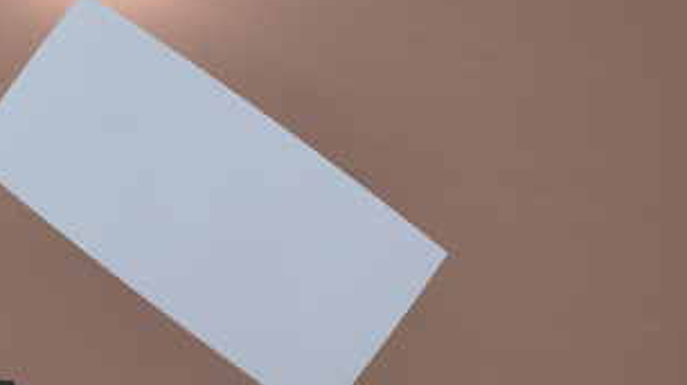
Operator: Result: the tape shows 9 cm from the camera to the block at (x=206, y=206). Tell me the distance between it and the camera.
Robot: 9 cm.
